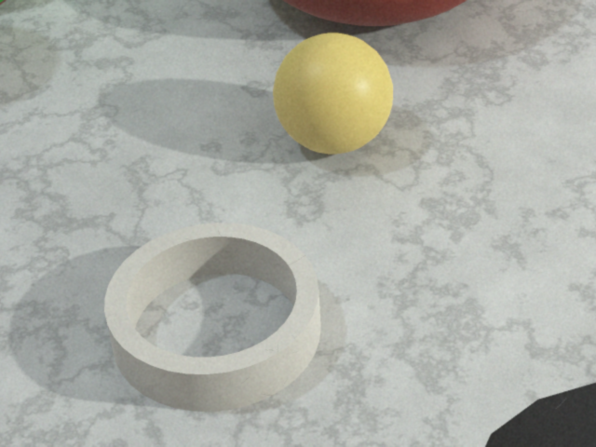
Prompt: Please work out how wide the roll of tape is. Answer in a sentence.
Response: The width across the roll of tape works out to 9.2 centimetres.

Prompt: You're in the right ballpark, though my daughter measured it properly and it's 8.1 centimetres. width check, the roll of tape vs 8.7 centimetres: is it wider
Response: No.

